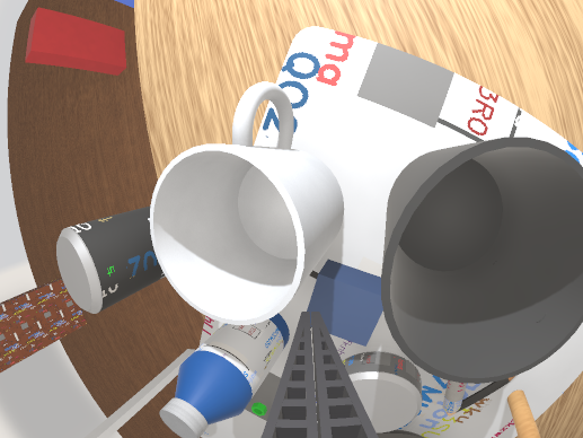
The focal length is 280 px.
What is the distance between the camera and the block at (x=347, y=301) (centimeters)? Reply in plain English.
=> The block at (x=347, y=301) sits about 18 centimetres away.
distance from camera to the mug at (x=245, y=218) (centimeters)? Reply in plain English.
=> It's about 22.3 centimetres away.
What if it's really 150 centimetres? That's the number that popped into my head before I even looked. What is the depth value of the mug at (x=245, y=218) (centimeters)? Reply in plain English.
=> 22.3 centimetres or so.
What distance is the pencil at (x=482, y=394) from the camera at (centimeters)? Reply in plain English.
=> 17.7 centimetres from the camera.
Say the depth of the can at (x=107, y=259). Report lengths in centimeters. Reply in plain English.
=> I'd say 12.5 centimetres.
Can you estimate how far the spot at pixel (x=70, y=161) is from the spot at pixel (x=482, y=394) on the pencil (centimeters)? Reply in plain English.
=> Approximately 248.9 centimetres.
